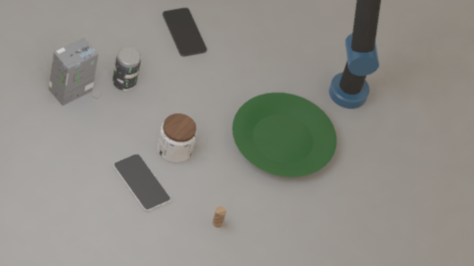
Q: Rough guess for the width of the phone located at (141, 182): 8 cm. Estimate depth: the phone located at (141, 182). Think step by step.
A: Actual span ≈ 7.5 cm
Opposite edges: (129, 191), (153, 174)
Apparent span = √((153 − 129)² + (191 − 174)²) = 29 px
Focal length ≈ 1840 px
Distance from the camera = focal length × actual span / apparent span = 1840 × 7.5 / 29 = 475.9 cm
